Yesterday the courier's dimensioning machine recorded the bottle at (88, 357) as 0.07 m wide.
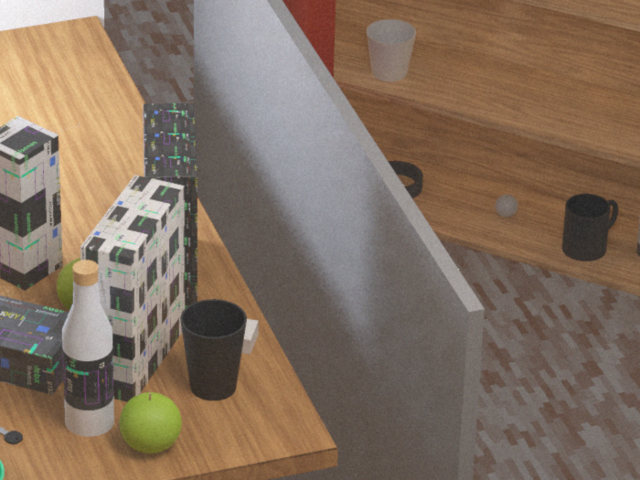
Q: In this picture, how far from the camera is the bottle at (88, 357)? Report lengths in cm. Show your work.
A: Physical size = 7.0 cm (your figure)
Edges: (63, 349), (112, 347)
Size in pixels = √((112 − 63)² + (349 − 347)²) = 49 px
Focal length ≈ 3050 px
Depth = focal length × physical size / size in pixels = 3050 × 7.0 / 49 = 435.7 cm
